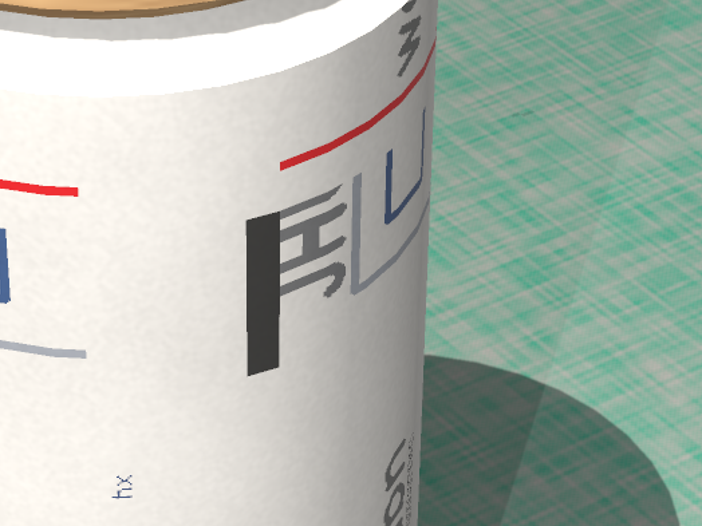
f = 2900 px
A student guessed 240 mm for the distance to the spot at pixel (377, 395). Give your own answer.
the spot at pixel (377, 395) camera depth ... 282 mm.
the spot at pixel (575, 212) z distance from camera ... 436 mm.
